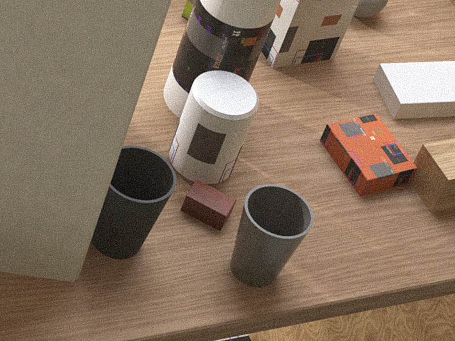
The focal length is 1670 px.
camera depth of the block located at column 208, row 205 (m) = 1.77
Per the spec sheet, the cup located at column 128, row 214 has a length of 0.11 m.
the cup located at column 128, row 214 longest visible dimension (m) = 0.11
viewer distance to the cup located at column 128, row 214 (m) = 1.54
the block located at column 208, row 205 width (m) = 0.05
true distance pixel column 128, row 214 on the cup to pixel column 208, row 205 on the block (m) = 0.13
